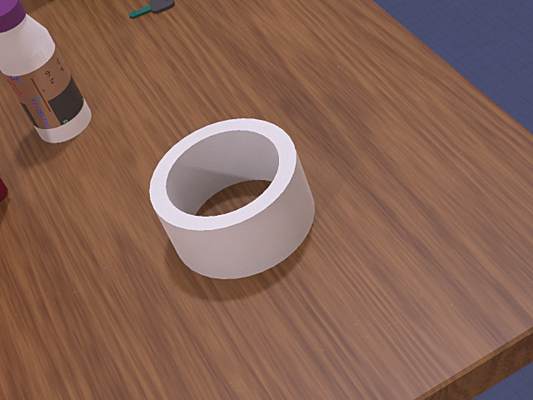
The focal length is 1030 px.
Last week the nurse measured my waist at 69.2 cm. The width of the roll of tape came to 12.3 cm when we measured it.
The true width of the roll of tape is 12.3 cm.
